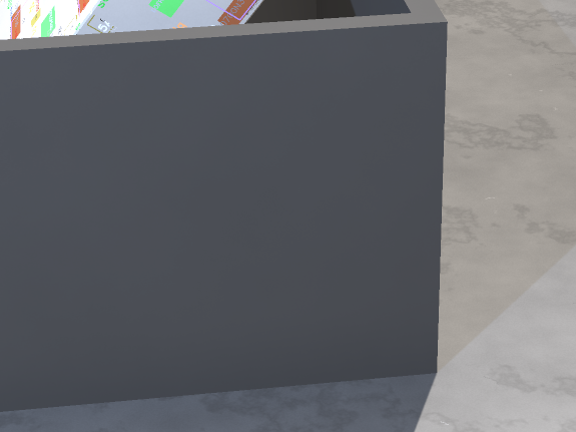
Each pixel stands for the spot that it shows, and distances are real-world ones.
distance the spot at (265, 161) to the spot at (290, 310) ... 2.9 inches.
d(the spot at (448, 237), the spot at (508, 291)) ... 2.4 inches.
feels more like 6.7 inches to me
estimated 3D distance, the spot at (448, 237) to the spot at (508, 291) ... 2.4 inches.
